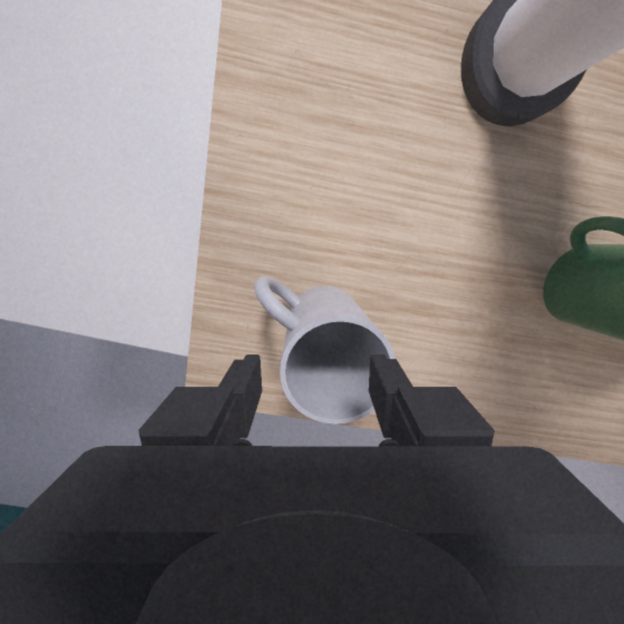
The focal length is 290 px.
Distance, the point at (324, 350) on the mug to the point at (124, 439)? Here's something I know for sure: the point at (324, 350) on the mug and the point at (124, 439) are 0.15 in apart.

That 0.15 in doesn't fit this picture. I'd estimate 45.9 in.

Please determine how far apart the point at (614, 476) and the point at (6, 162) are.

It's about 76.7 in.

